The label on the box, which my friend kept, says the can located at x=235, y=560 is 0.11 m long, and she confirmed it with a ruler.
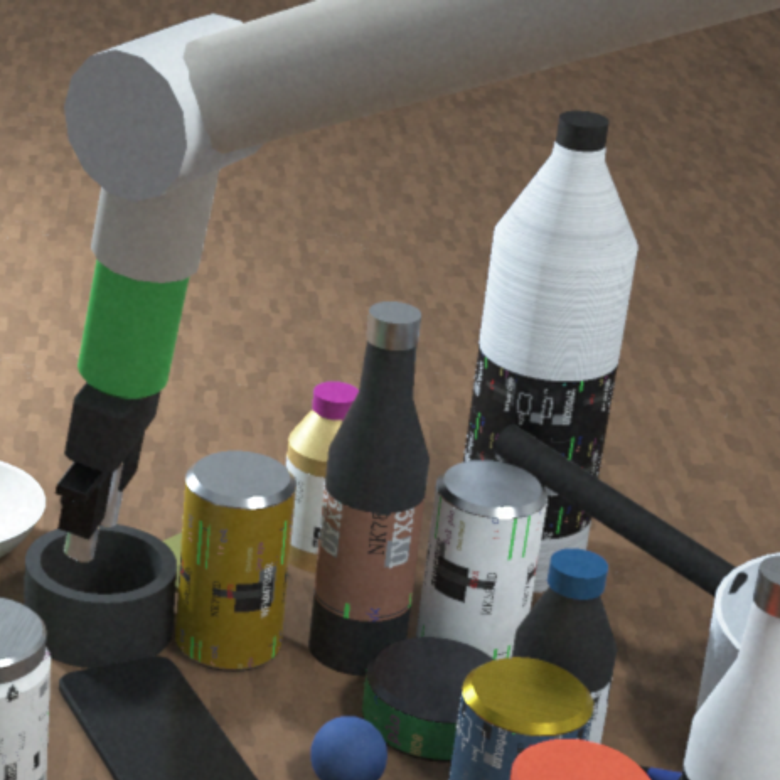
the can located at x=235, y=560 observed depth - 1.03 m
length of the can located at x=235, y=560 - 0.11 m
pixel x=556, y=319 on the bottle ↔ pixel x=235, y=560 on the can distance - 0.21 m
